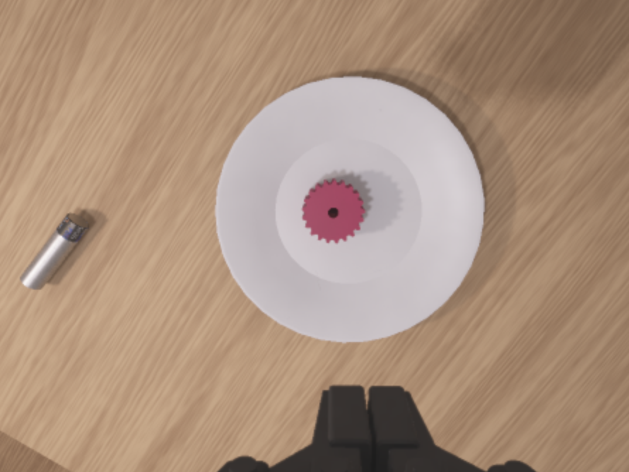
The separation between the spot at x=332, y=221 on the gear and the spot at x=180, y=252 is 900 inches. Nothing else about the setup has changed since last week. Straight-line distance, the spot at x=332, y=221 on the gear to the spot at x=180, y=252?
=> 900 inches can't be right. It looks like about 5 inches.
